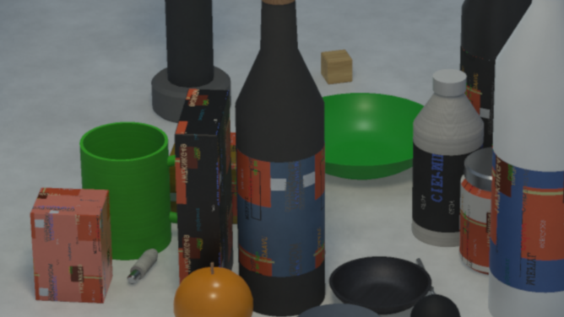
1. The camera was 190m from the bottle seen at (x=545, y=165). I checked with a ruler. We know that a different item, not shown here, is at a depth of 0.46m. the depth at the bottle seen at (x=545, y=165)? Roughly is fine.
About 1.9m, going by the photo. Is 190m a typo?
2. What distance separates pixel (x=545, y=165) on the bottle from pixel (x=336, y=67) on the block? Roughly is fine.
0.5m
